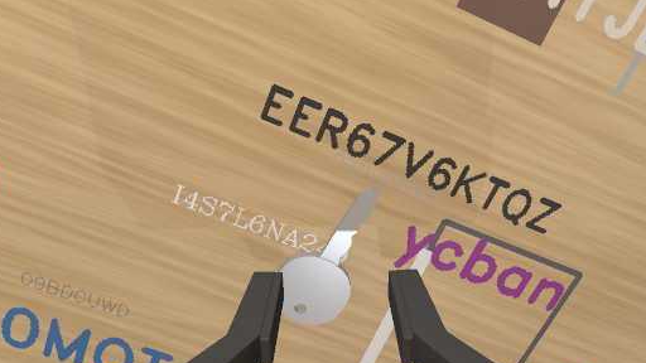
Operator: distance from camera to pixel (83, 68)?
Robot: ~126 mm
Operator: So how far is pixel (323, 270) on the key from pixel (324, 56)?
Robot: ~68 mm
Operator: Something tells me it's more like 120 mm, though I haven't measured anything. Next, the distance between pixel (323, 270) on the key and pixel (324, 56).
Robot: ~68 mm
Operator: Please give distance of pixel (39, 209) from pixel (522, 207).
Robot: ~155 mm
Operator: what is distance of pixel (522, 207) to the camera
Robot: ~138 mm
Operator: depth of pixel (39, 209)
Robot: ~140 mm
